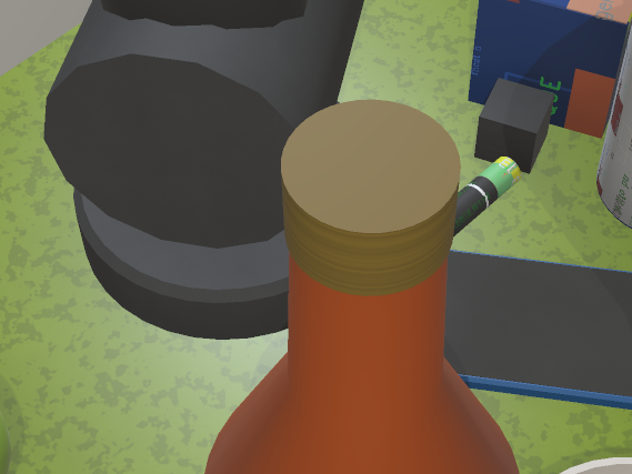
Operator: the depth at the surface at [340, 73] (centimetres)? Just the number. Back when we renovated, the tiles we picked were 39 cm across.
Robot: 50
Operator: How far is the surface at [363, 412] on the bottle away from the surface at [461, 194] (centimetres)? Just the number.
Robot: 35
